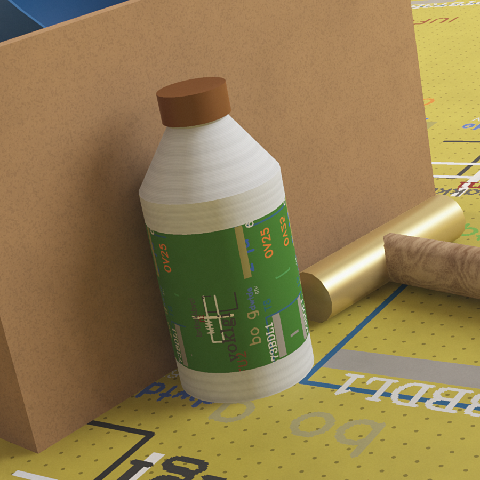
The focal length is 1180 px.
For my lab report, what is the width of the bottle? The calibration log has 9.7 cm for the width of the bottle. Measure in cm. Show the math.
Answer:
True span ~ 9.7 cm (your figure)
Answer: 9.7 cm
